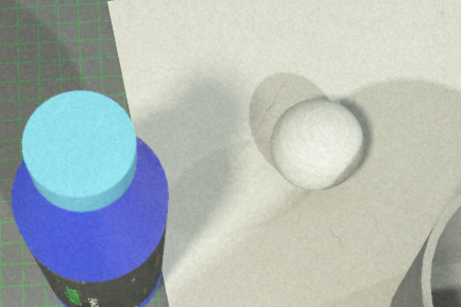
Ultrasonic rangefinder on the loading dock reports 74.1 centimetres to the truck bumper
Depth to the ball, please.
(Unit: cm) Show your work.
Actual span ≈ 3.9 cm
Opposite edges: (283, 177), (349, 111)
Span in the image = √((349 - 283)² + (177 - 111)²) = 93 px
Focal length ≈ 790 px
Depth = focal length × actual span / span in the image = 790 × 3.9 / 93 = 33.1 cm
